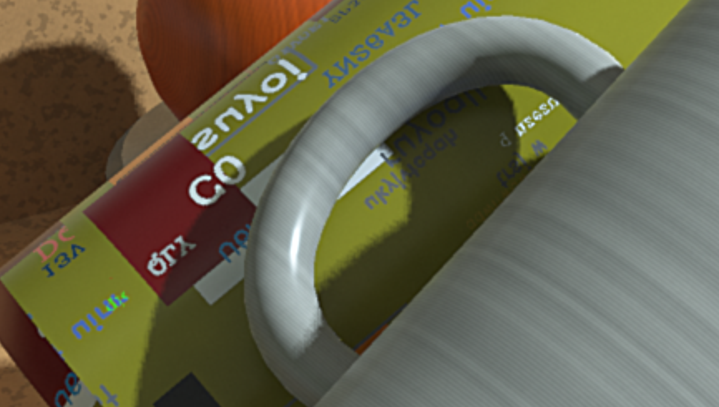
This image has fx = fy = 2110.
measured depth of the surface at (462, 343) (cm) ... 24.8
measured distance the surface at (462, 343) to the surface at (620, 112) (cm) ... 3.7
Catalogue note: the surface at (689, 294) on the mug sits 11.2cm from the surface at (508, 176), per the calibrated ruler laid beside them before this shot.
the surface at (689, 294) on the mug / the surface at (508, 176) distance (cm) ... 11.2
